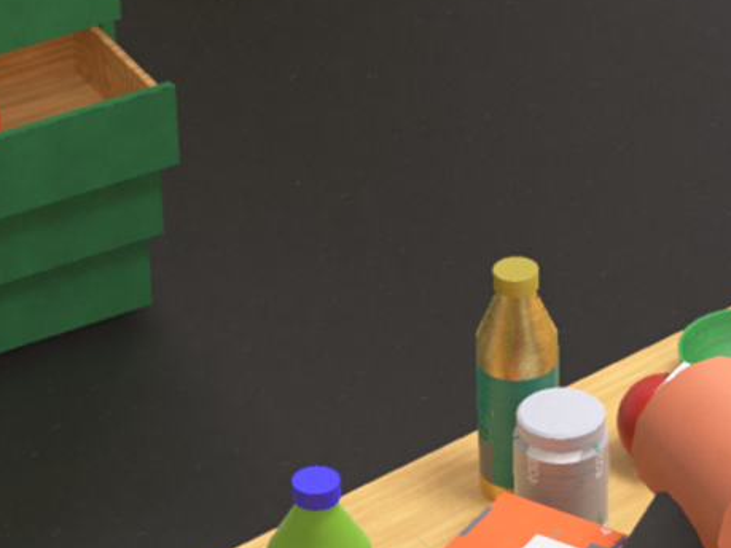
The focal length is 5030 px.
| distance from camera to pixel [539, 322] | 3.35 metres |
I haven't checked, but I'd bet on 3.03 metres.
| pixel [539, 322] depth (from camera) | 3.35 metres |
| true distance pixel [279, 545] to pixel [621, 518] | 0.33 metres |
